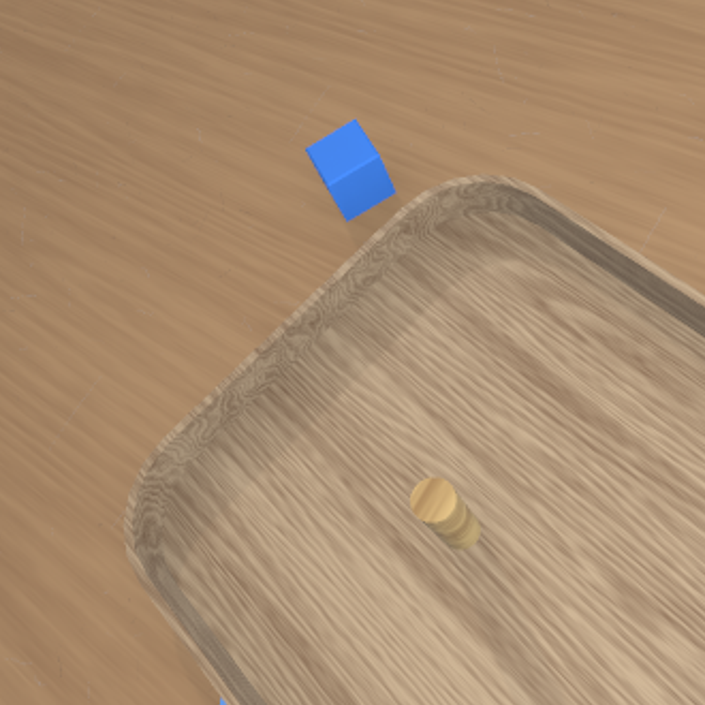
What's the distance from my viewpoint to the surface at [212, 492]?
40.7 centimetres
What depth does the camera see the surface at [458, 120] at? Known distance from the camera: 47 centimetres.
47 centimetres
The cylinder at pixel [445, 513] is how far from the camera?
29.4 centimetres
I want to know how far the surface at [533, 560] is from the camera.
32.7 centimetres
